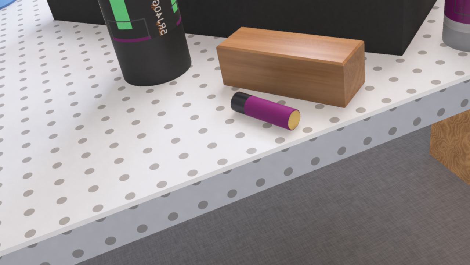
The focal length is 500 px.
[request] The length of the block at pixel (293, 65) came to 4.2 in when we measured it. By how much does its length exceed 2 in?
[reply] 2.2 in
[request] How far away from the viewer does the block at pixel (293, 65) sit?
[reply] ~13.3 in
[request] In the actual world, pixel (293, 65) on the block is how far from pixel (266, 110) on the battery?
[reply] ~1.5 in
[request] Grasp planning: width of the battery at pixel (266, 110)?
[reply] ~0.5 in
